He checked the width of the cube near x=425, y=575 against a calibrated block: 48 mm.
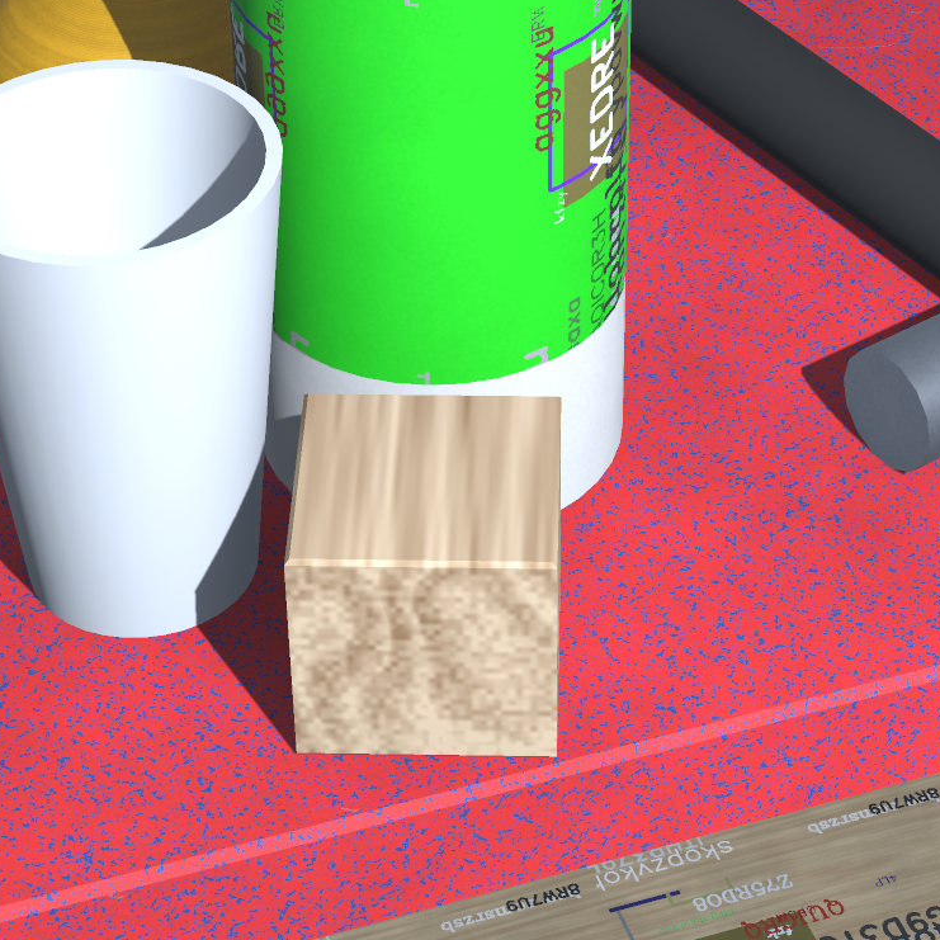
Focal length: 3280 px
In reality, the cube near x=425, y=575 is 48 mm wide.
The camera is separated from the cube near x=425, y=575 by 572 mm.
